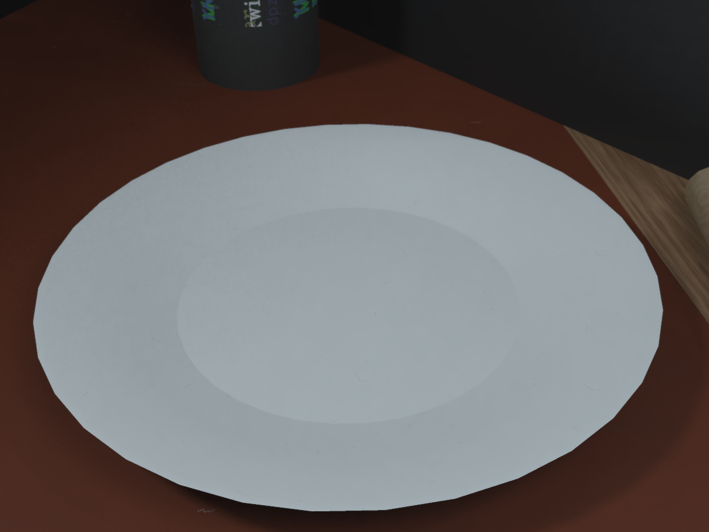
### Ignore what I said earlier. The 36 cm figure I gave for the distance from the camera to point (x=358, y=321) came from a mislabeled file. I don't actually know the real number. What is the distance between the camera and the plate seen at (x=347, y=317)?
36.7 cm.

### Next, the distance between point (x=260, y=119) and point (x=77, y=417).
25.6 cm.

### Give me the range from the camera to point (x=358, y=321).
36.5 cm.

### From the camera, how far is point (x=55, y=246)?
41.8 cm.

